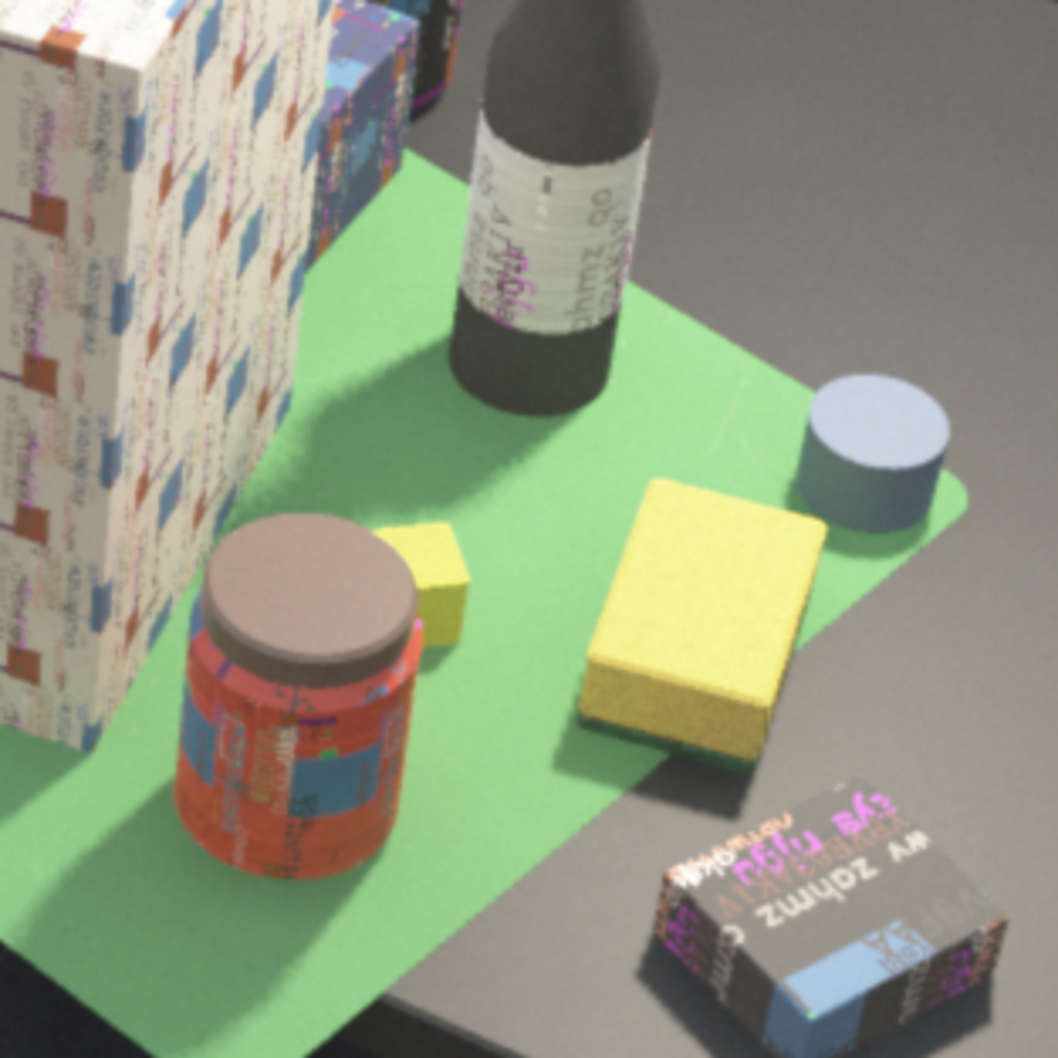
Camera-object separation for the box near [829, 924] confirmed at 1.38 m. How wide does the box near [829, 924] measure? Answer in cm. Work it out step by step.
Distance from the camera = 138.0 cm (your figure)
Opposite edges: (712, 986), (947, 860)
Size in the image = sqrt((947 - 712)^2 + (986 - 860)^2) = 267 px
Focal length: about 4270 px
Actual size = distance from the camera * size in the image / focal length = 138.0 * 267 / 4270 = 8.6 cm
